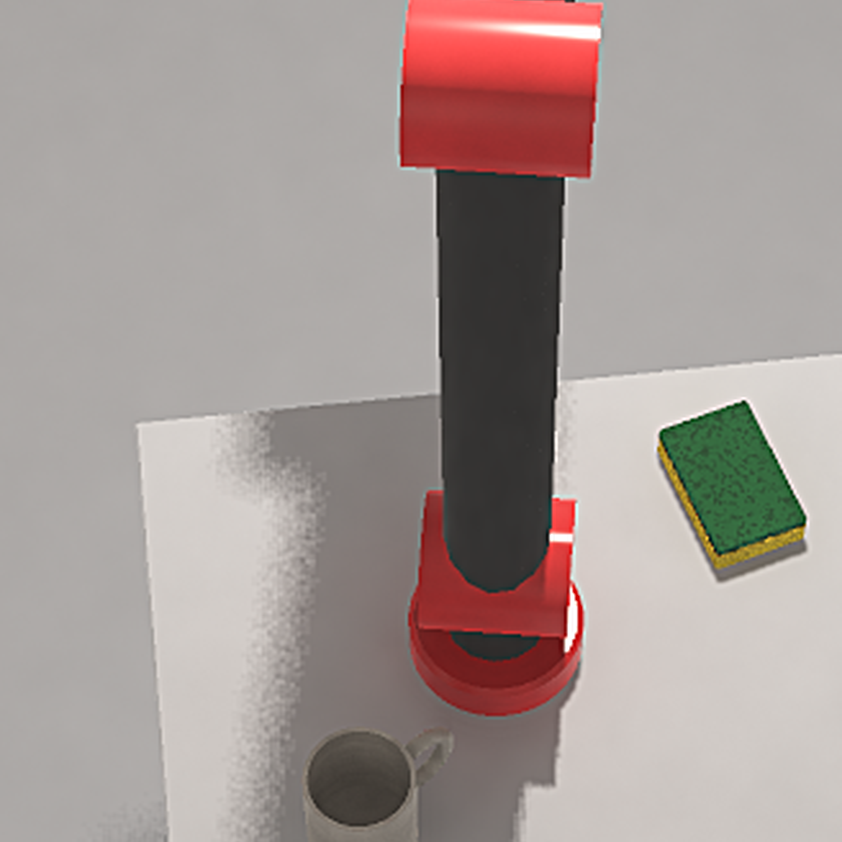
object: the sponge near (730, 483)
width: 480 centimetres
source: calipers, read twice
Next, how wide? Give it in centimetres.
I think there's been a mix-up: it looks like 7 centimetres, not 480 centimetres.
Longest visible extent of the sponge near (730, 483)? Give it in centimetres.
10 centimetres
